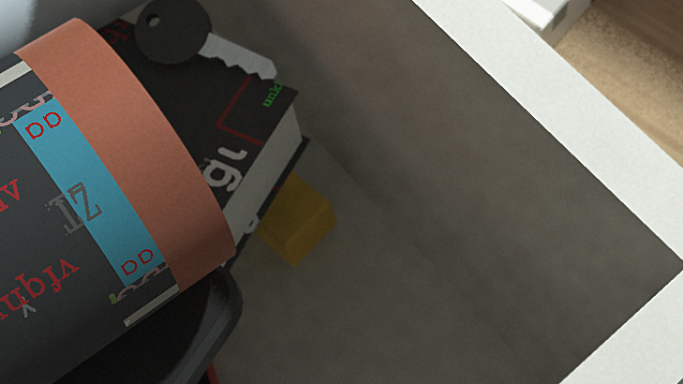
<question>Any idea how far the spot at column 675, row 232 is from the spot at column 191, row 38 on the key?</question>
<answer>It comes to 16.2 cm.</answer>
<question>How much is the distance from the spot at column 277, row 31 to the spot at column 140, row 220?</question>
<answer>Estimated: 12.6 cm.</answer>
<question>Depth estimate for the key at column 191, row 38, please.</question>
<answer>Its depth is about 30 cm.</answer>
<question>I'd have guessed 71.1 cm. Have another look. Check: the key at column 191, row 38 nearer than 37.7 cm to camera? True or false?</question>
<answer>True</answer>
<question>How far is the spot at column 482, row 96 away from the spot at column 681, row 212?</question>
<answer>It comes to 4.8 cm.</answer>
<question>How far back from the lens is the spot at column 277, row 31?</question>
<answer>32.4 cm or so.</answer>
